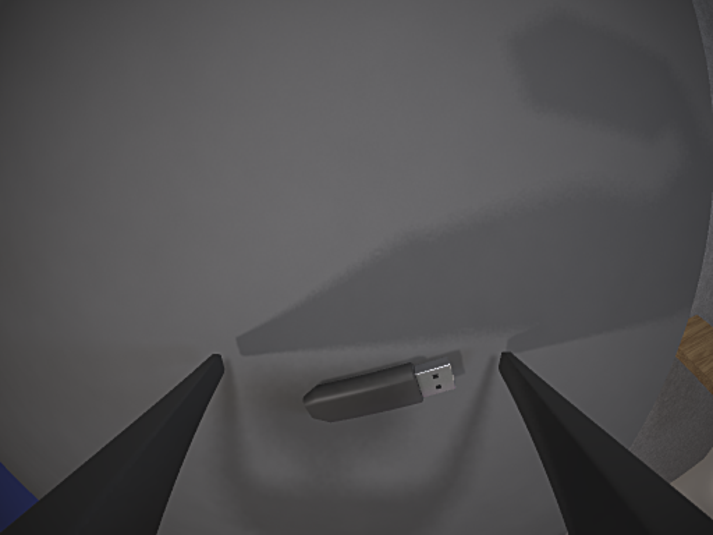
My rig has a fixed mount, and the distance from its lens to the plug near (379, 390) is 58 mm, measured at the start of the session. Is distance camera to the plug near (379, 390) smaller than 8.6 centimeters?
Yes.

